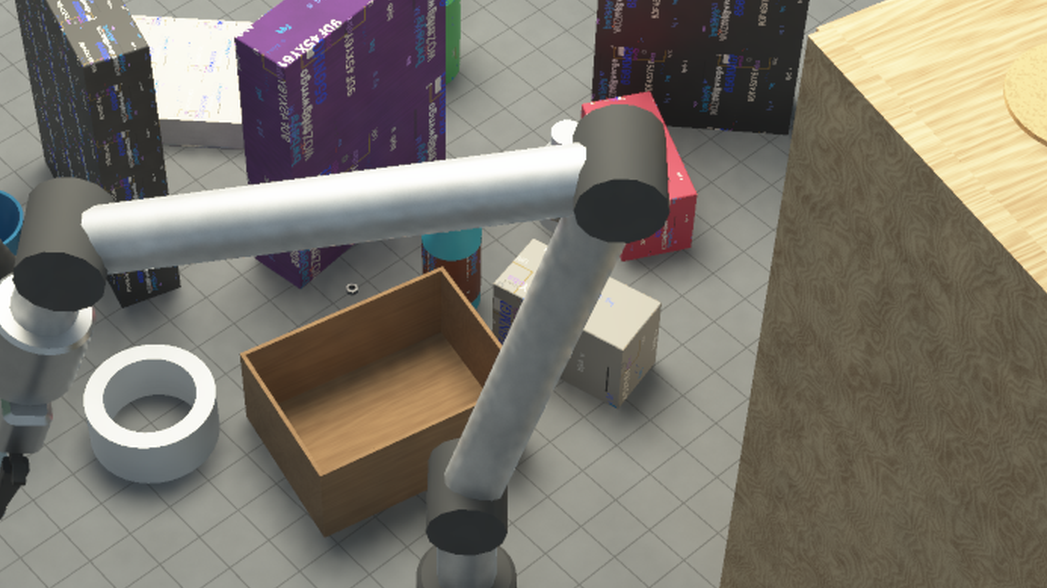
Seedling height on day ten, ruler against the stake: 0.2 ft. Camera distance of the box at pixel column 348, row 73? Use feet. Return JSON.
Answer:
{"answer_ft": 6.2}
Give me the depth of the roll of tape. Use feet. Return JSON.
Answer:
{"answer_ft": 6.3}
